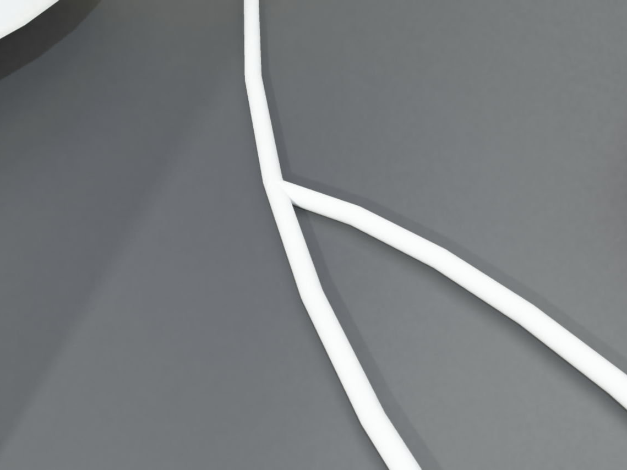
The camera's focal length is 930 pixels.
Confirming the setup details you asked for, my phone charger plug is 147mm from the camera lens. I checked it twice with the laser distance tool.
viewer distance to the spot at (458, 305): 213mm.
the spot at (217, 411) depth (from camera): 194mm.
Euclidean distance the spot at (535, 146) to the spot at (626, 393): 90mm.
